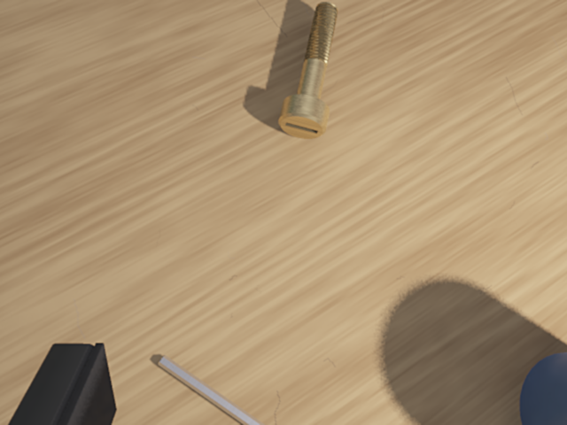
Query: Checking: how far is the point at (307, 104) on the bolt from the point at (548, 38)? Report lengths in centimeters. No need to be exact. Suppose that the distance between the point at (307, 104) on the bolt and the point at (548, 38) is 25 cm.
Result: 25 cm.
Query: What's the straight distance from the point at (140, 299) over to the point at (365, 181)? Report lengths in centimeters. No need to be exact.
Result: 18 cm.
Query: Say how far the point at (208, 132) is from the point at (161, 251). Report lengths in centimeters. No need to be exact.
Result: 9 cm.
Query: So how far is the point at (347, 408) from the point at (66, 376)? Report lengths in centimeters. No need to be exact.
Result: 29 cm.
